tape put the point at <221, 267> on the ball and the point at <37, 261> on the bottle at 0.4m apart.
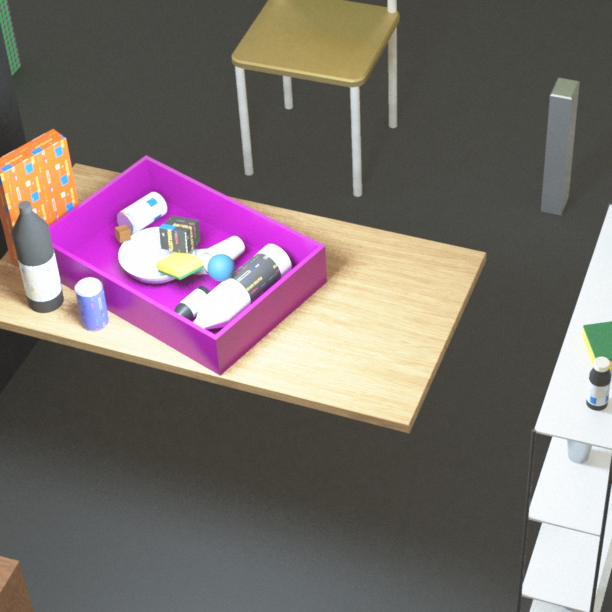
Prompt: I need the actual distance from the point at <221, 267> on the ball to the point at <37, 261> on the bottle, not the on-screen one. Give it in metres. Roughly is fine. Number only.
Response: 0.4

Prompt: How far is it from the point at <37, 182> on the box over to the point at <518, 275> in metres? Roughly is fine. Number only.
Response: 1.5

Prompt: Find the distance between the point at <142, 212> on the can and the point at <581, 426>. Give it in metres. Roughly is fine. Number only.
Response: 1.2

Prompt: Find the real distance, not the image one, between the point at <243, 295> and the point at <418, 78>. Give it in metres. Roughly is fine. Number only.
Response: 1.8

